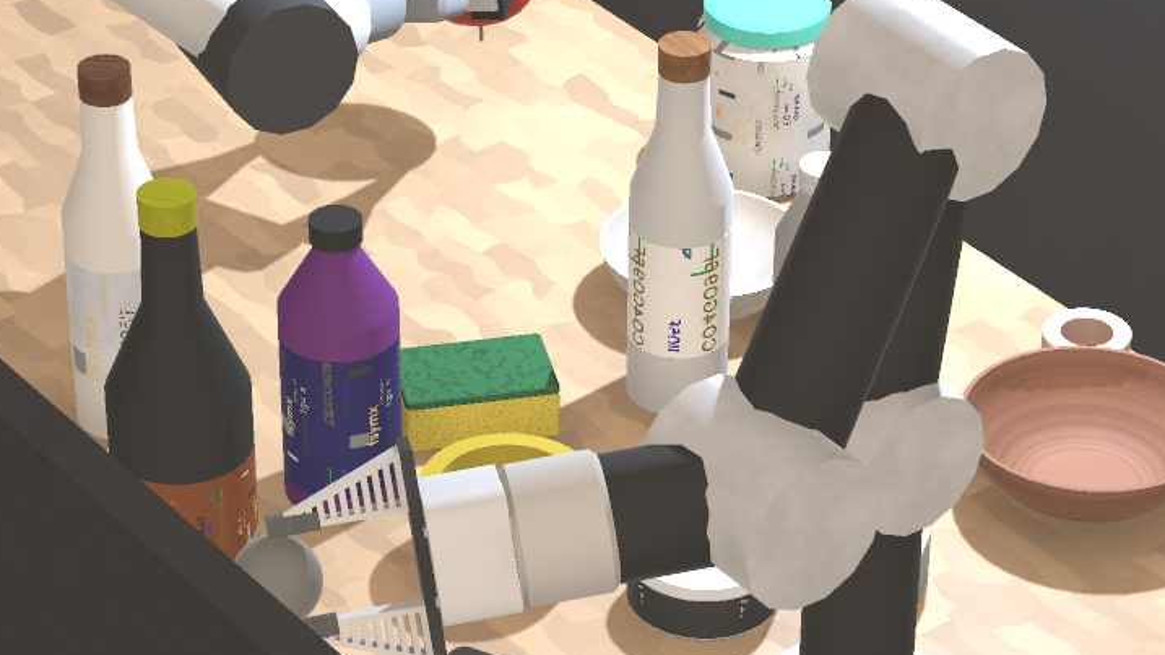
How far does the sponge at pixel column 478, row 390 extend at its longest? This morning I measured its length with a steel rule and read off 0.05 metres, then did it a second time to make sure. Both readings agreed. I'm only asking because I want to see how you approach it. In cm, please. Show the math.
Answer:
Actual size ≈ 5.0 cm, as given
So the length is 5.0 cm.
